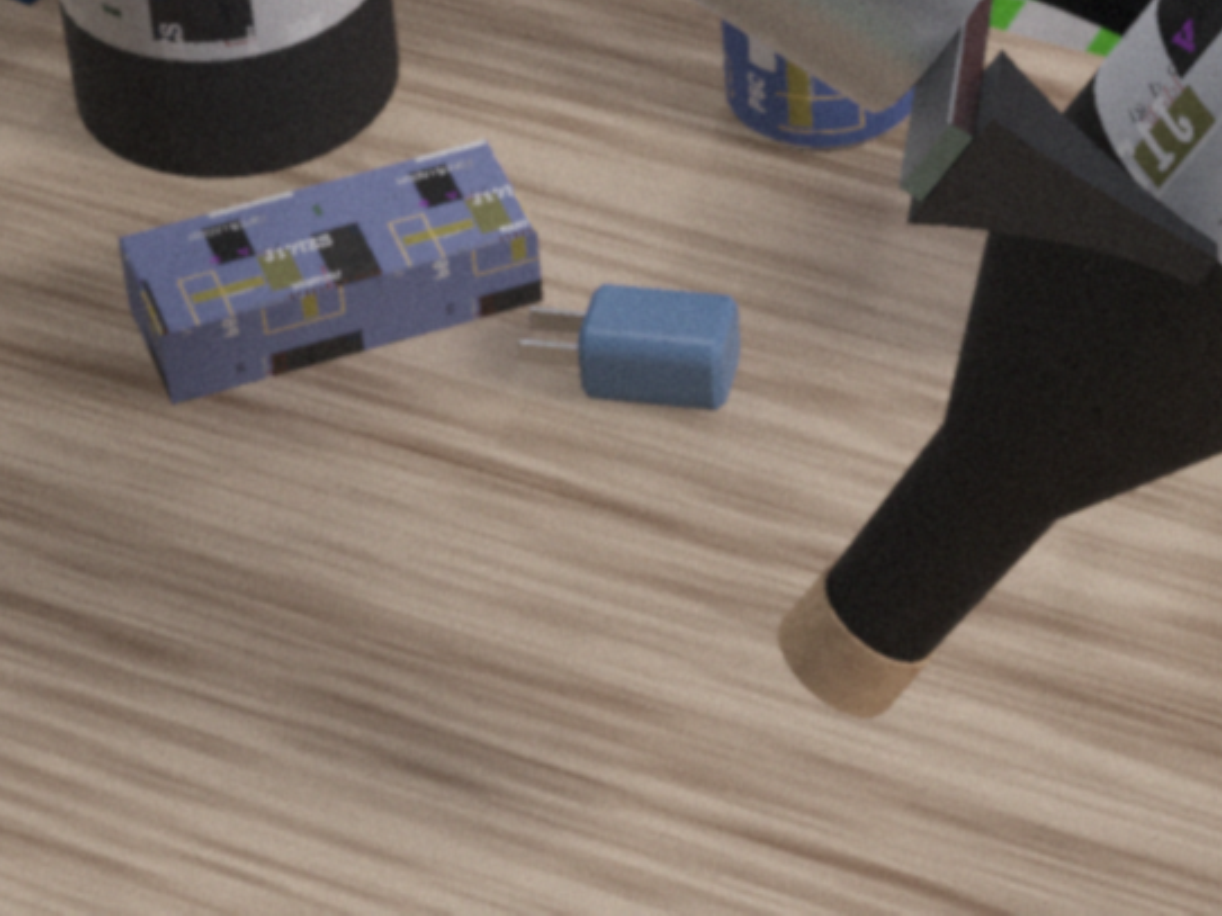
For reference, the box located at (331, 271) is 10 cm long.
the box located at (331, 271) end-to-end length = 10 cm
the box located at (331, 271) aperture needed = 4 cm
